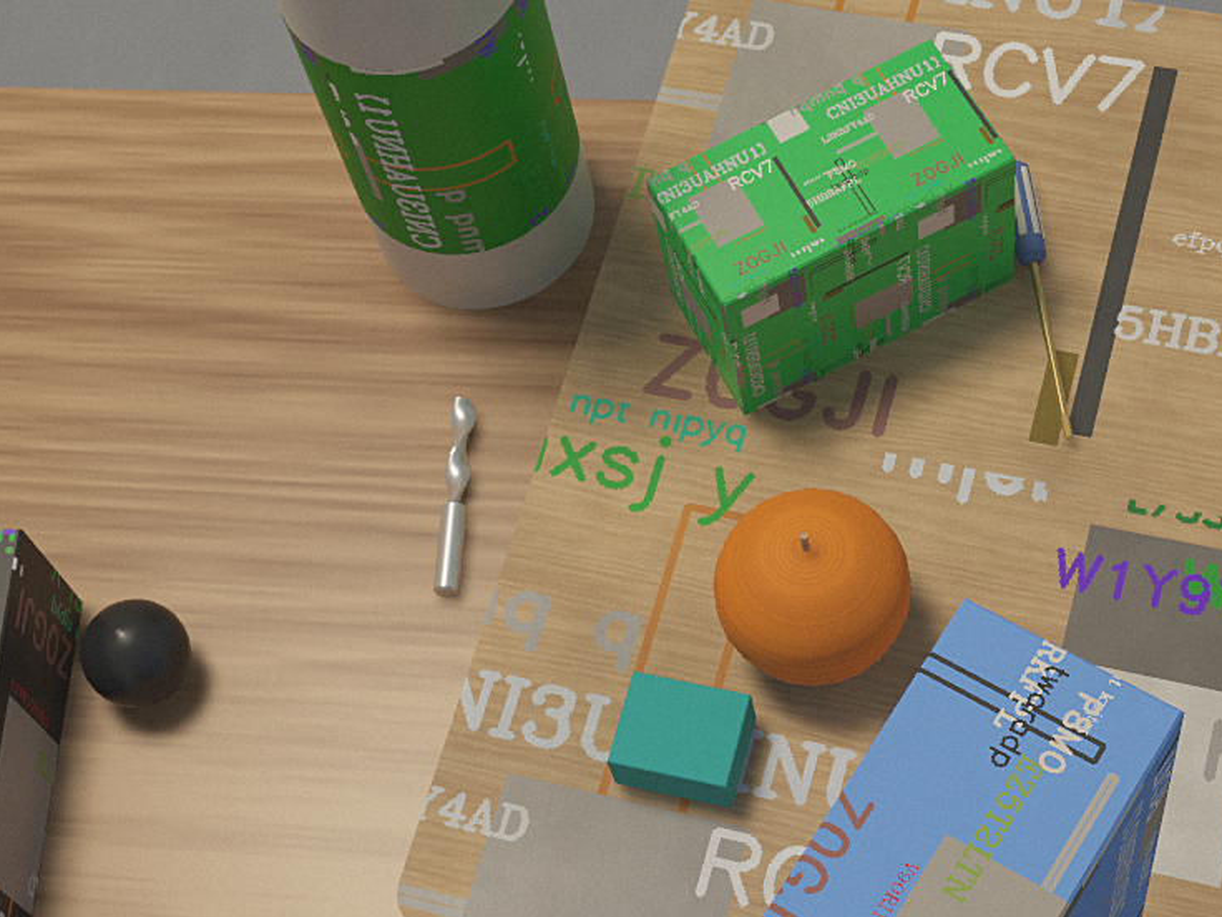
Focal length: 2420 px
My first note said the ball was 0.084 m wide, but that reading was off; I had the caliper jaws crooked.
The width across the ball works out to 0.038 m.
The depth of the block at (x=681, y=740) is 0.836 m.
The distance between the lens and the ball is 0.863 m.
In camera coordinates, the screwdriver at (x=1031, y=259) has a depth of 0.911 m.
